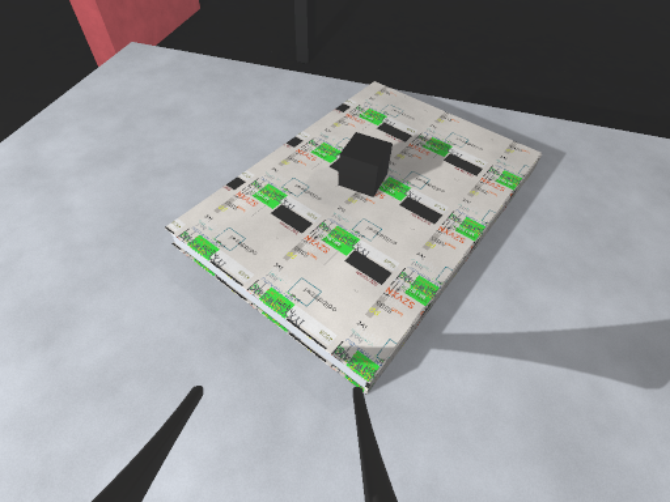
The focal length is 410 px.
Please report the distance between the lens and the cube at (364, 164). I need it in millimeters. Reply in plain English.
The cube at (364, 164) has a depth from the camera of 276 mm.
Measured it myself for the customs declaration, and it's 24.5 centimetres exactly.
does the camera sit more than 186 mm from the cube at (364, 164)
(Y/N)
Y
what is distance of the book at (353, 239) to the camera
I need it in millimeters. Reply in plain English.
Relative to the camera, the book at (353, 239) sits at a depth of 239 mm.
